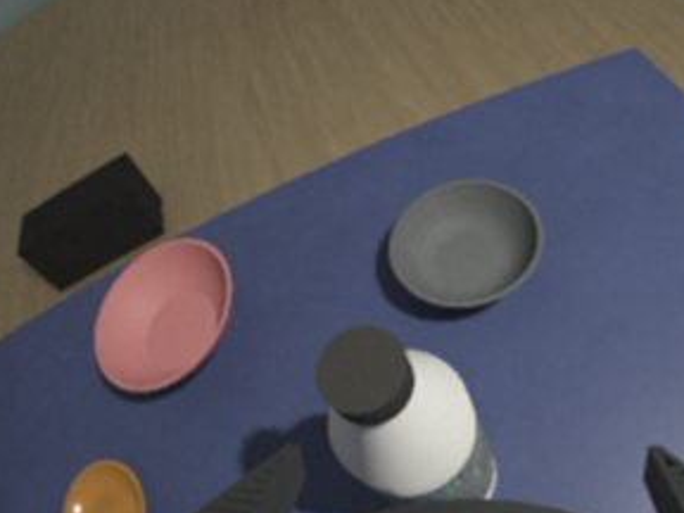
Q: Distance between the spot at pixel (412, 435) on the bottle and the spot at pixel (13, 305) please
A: approximately 2099 mm
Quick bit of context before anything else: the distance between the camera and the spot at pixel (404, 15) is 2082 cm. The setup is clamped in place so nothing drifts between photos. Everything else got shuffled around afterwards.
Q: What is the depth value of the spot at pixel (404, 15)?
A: About 2082 mm, going by the photo. Is 2082 cm a typo?
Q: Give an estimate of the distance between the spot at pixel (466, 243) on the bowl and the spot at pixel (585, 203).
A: approximately 89 mm
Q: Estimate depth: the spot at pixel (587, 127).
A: approximately 408 mm
